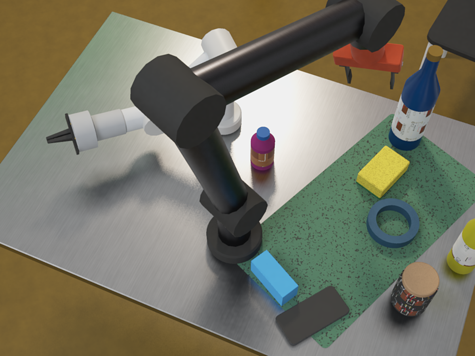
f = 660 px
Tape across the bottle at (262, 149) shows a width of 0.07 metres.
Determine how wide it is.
0.07 metres

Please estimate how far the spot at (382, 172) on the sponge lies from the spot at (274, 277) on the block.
approximately 0.46 metres

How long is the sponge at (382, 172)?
approximately 0.14 metres

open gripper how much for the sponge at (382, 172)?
approximately 0.09 metres

